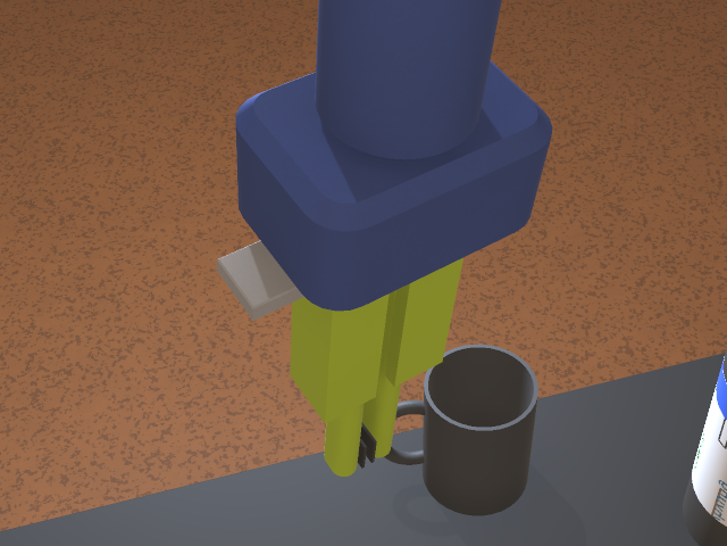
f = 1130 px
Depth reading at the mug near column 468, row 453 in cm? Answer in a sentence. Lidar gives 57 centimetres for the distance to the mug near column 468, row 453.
The camera sees the mug near column 468, row 453 at a depth of 57 cm.
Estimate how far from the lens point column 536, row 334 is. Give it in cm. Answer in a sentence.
The camera is separated from point column 536, row 334 by 131 cm.
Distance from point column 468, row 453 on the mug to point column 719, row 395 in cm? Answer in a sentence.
A straight line from point column 468, row 453 on the mug to point column 719, row 395 would be 12.5 cm long.
